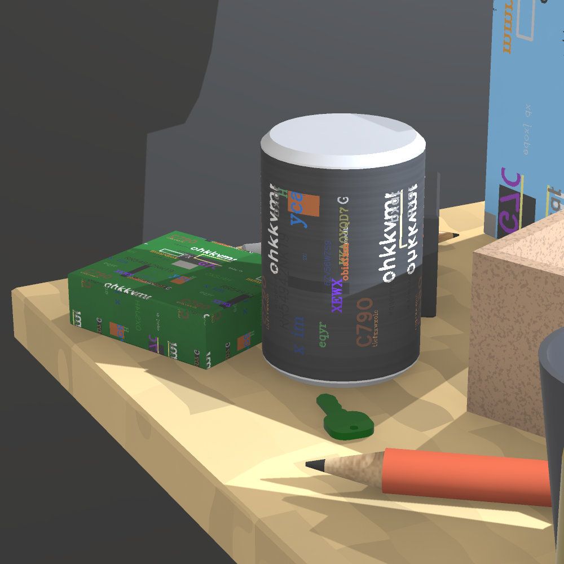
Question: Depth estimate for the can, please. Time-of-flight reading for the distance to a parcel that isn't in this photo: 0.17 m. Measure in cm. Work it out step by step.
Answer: True span ≈ 7.3 cm
Endpoints: (261, 250), (422, 250)
Apparent span = 422 - 261 = 161 px
Focal length ≈ 1720 px
Distance from the camera = focal length · true span / apparent span = 1720 · 7.3 / 161 = 78.0 cm
